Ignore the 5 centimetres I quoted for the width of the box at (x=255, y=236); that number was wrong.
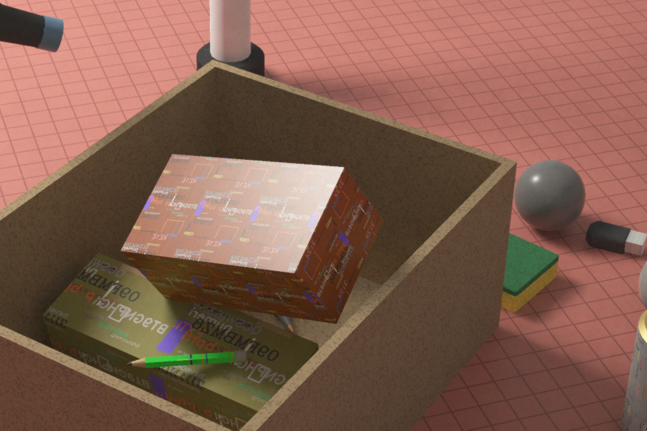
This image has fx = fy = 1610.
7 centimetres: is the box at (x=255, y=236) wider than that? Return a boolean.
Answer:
true
